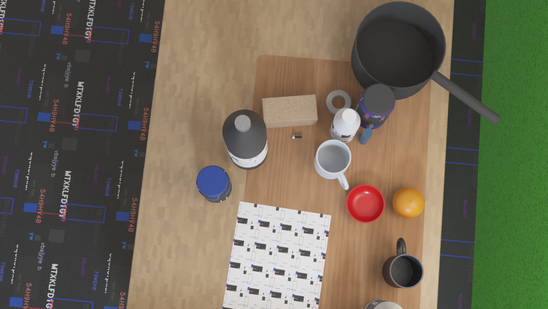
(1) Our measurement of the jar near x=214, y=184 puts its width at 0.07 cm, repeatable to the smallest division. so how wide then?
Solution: About 0.07 meters, going by the photo. Is 0.07 cm a typo?
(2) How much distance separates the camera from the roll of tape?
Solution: 1.68 meters
